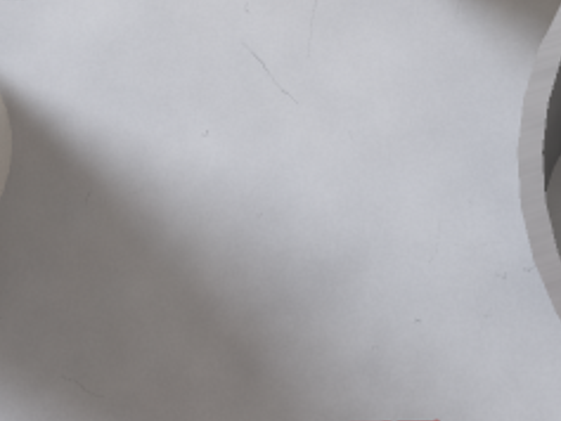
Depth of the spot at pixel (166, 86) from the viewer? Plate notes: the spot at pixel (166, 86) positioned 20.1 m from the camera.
Roughly 20.1 centimeters. The 20.1 m figure must have the wrong number or unit.
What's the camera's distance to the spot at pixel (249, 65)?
The depth is 19.8 centimeters.
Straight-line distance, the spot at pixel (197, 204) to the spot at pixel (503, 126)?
approx 7.4 centimeters
